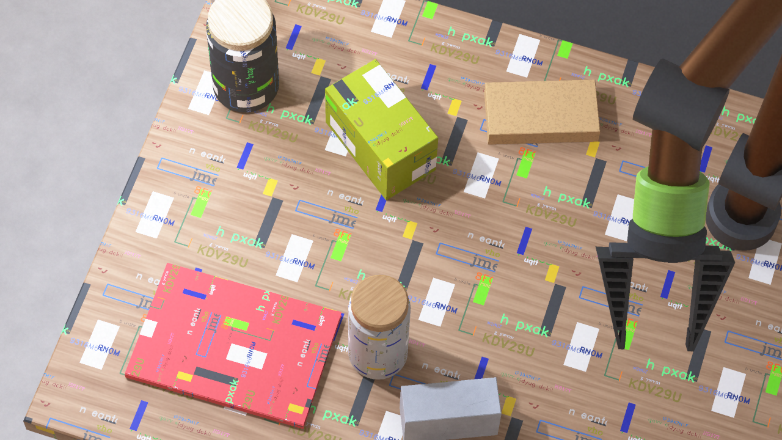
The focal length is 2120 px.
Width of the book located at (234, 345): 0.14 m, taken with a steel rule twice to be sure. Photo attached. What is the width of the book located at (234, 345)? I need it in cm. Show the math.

True size = 14.0 cm, as given
Answer: 14.0 cm
